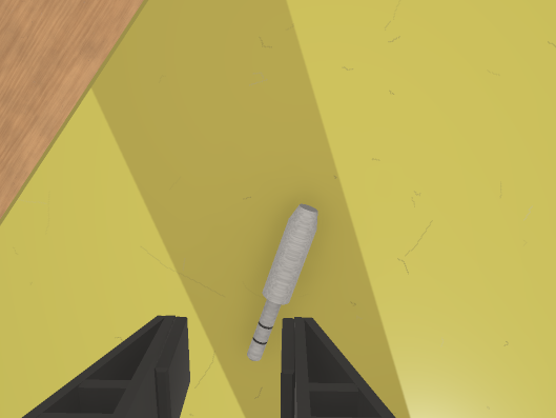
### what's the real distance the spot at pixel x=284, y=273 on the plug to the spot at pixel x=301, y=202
Close to 2.9 centimeters.

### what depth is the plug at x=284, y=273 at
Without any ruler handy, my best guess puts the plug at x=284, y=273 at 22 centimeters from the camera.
Roughly 20.2 centimeters.

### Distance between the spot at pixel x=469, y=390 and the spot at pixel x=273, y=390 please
roughly 8.6 centimeters

